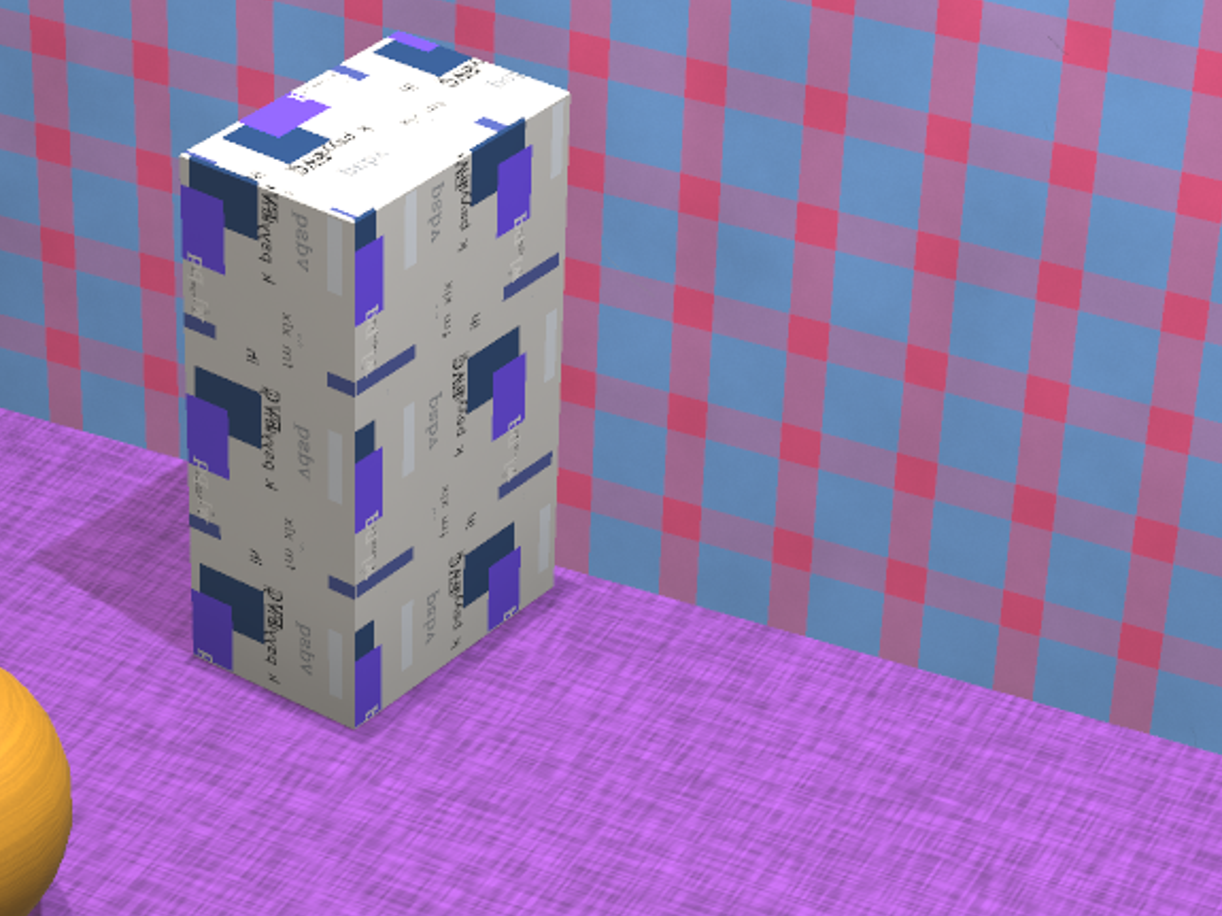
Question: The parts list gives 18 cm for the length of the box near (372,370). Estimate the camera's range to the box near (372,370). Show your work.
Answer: Real size ≈ 18.0 cm (as stated)
Endpoints: (374, 45), (374, 713)
Size in the image = 713 - 45 = 668 px
Focal length ≈ 4250 px
Distance = focal length * real size / size in the image = 4250 * 18.0 / 668 = 114.5 cm
